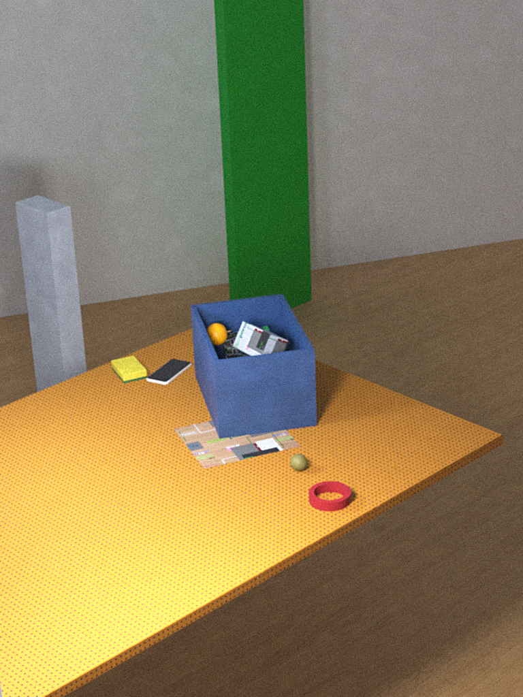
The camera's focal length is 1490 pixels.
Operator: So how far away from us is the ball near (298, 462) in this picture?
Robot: 3.68 m.
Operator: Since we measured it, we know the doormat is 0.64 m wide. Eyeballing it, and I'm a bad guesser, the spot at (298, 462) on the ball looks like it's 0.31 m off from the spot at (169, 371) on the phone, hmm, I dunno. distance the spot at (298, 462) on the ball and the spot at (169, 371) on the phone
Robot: The distance is about 0.68 m.
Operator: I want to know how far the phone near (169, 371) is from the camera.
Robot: The camera is 4.22 m from the phone near (169, 371).
